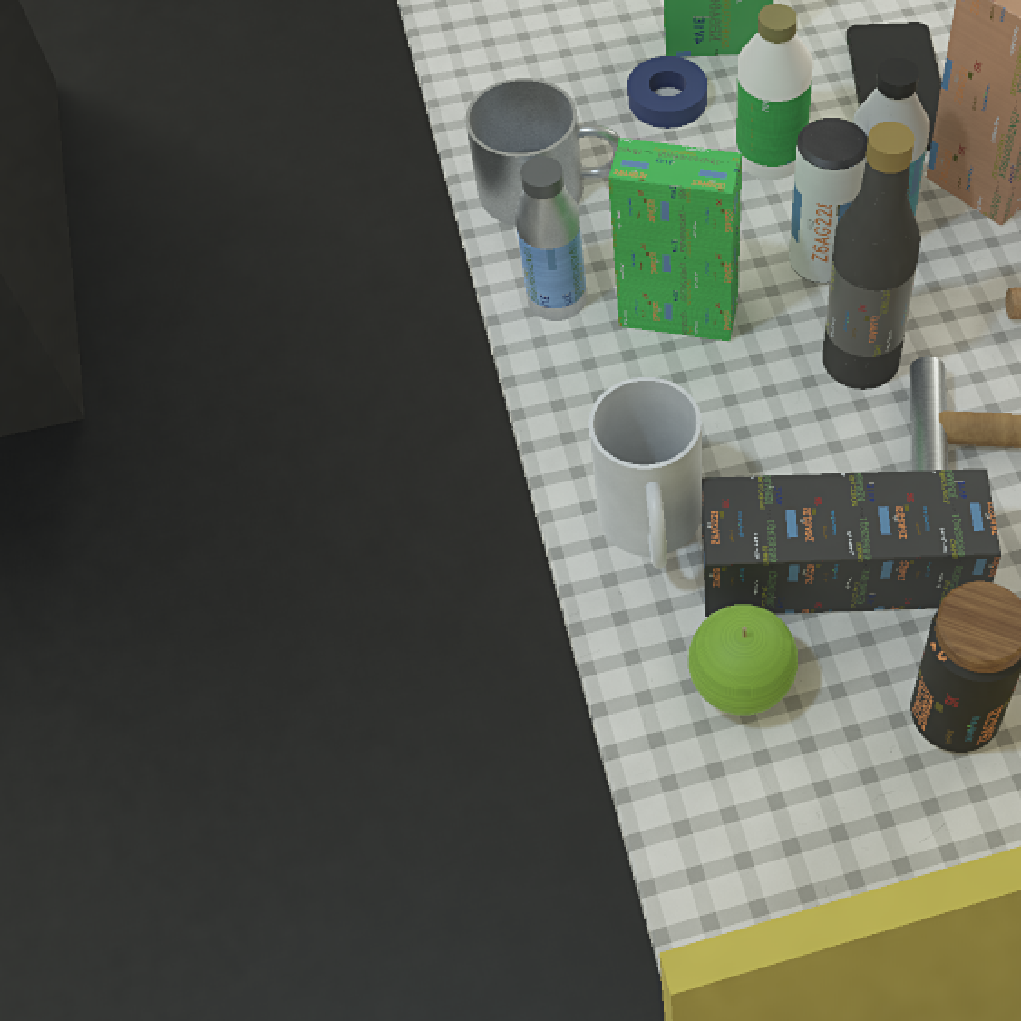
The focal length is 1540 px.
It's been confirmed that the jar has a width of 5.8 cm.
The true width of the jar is 5.8 cm.
